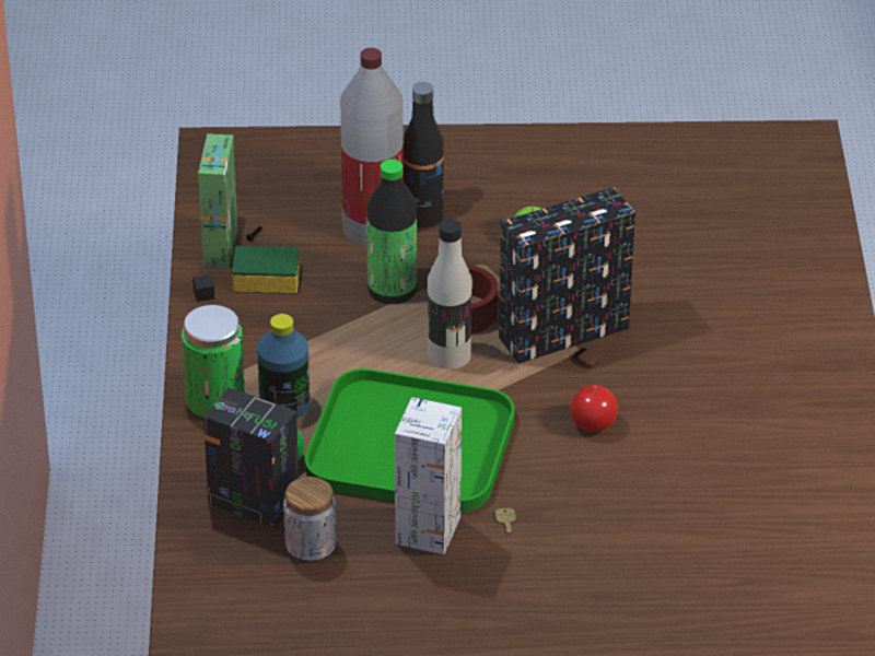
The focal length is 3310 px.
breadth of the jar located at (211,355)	0.08 metres
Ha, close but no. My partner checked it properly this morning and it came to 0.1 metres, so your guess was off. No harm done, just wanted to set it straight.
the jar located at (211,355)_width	0.1 metres
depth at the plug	5.9 metres
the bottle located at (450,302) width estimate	0.07 metres
